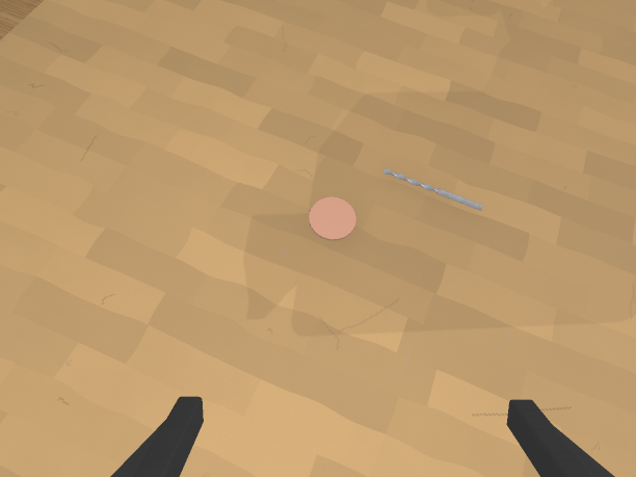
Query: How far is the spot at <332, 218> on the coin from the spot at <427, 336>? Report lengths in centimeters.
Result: 7.2
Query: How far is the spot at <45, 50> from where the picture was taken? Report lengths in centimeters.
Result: 24.9
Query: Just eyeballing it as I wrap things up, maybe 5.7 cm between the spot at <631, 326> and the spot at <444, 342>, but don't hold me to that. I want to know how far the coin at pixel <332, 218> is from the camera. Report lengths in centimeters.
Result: 21.1
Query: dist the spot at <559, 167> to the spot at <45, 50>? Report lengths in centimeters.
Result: 30.6
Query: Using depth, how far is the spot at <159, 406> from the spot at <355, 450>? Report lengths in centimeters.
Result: 8.2
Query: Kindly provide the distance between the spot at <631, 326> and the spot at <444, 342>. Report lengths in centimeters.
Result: 9.2
